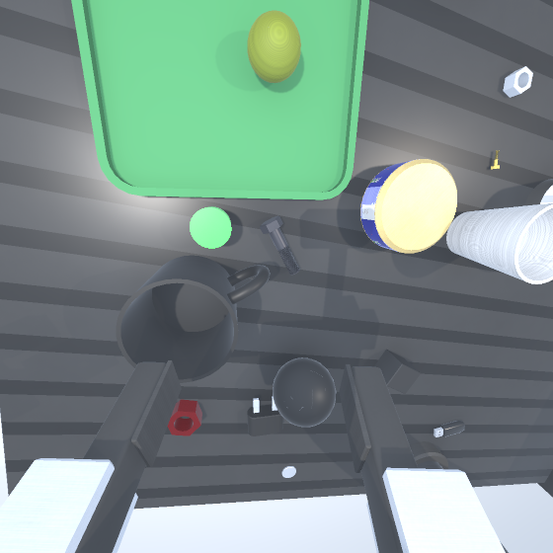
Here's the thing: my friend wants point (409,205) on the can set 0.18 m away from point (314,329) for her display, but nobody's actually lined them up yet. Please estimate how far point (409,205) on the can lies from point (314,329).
0.158 m

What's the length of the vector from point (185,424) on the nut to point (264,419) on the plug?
0.089 m

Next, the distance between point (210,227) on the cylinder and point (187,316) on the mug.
0.1 m

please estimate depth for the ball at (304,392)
0.238 m

